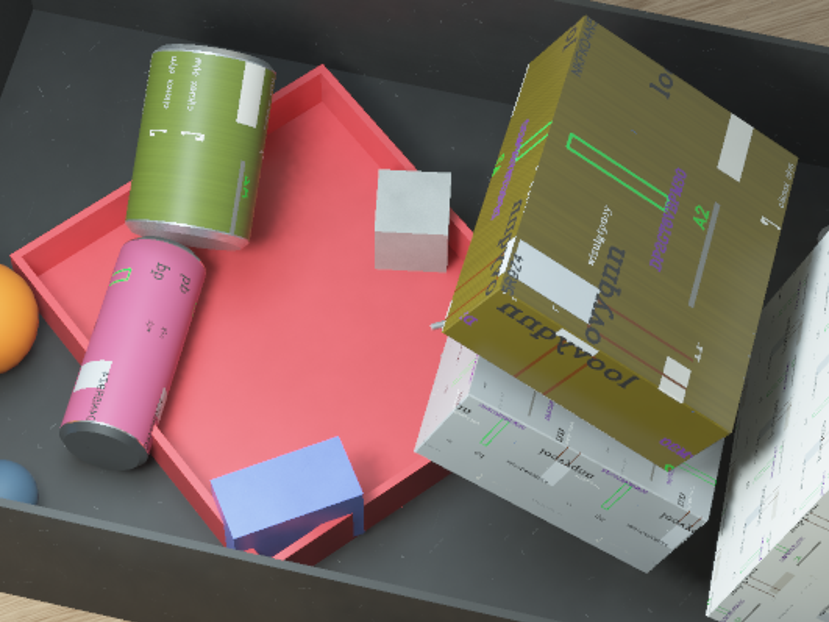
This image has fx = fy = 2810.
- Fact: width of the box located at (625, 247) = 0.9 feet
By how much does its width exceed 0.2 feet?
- 0.7 feet.
